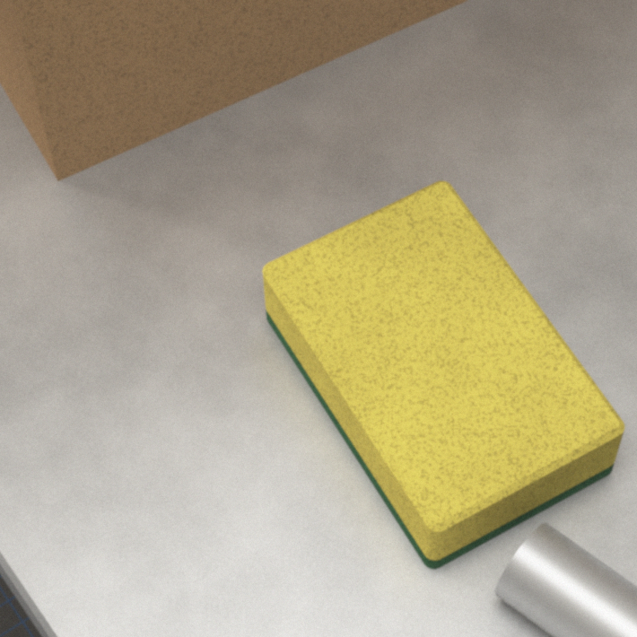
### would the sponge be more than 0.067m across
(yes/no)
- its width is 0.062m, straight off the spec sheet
No.

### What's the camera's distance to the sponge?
0.454m.

